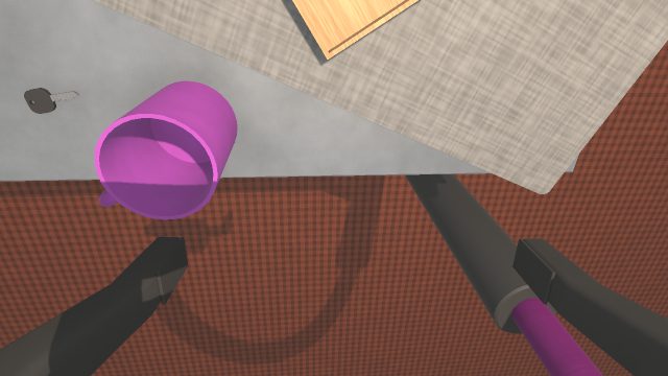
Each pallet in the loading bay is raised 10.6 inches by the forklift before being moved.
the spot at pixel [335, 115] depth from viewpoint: 14.2 inches
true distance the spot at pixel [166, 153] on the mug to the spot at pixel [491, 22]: 12.9 inches
